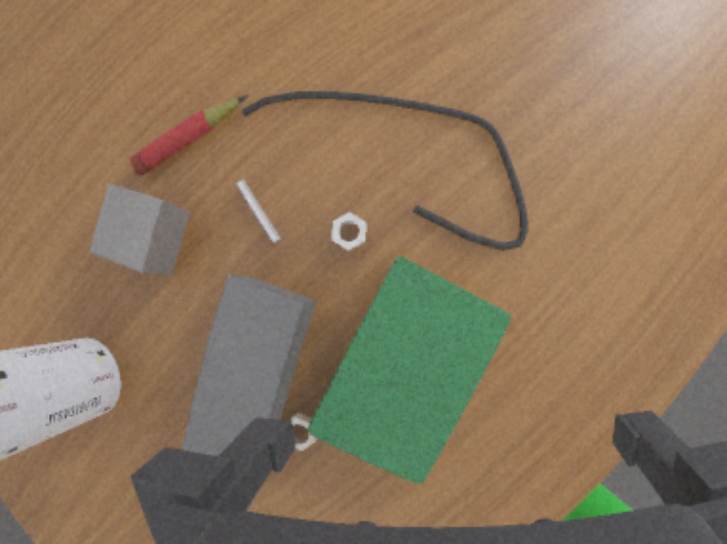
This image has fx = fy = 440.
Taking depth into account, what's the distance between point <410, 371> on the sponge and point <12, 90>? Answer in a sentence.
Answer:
In the real scene, point <410, 371> on the sponge and point <12, 90> are separated by 40.9cm, point to point.
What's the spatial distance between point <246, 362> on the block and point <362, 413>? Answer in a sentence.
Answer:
The direct distance between point <246, 362> on the block and point <362, 413> works out to 6.9cm.
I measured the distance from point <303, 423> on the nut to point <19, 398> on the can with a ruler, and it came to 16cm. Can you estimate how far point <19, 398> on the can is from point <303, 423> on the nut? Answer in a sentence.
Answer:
The segment joining point <303, 423> on the nut and point <19, 398> on the can has a length of 16cm.
